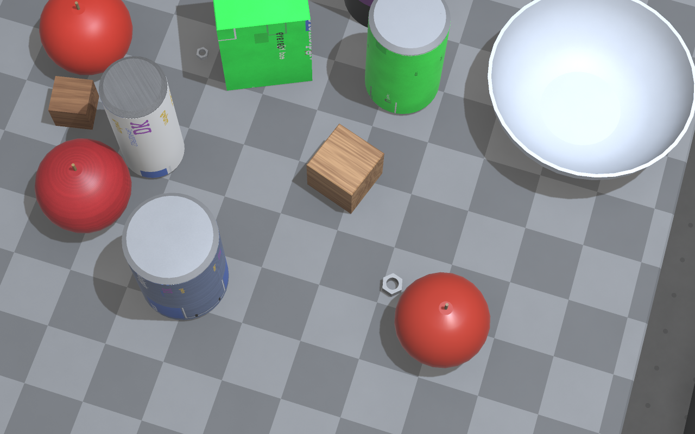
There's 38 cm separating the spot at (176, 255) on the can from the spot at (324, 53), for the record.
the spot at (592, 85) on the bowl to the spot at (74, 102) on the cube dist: 63 cm.
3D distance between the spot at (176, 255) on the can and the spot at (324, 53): 38 cm.
